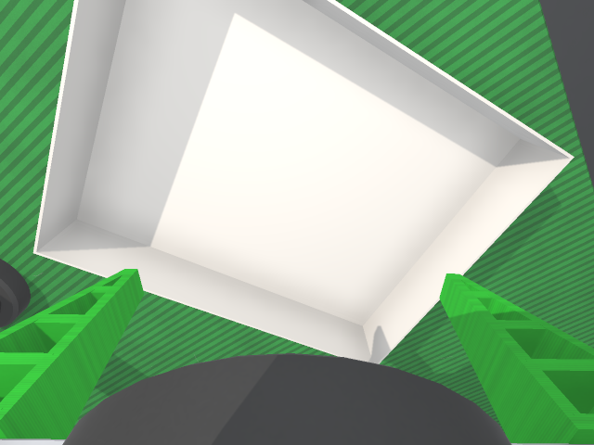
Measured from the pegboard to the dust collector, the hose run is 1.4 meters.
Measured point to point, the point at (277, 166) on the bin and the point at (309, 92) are 0.064 meters apart.
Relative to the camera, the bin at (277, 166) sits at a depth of 0.272 meters.
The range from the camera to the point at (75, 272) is 0.322 meters.
